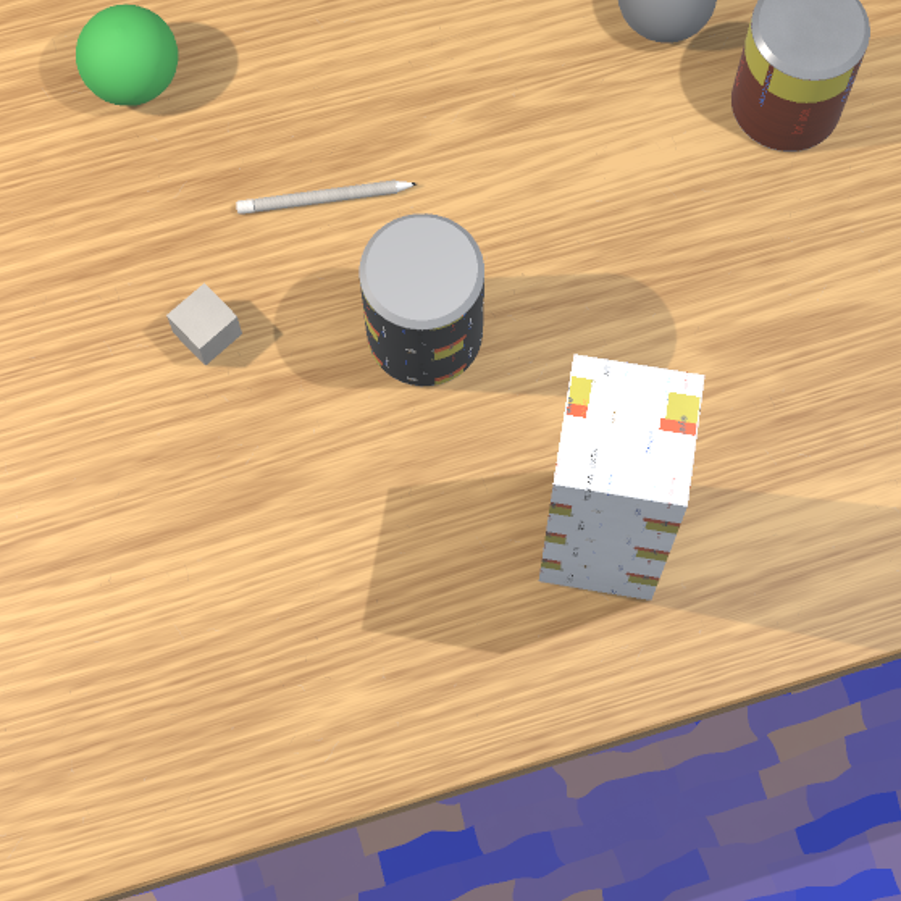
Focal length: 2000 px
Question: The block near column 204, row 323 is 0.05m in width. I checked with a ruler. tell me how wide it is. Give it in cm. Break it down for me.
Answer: True size ≈ 5.0 cm (from the question)
No estimate is needed, so the answer is 5.0 cm.
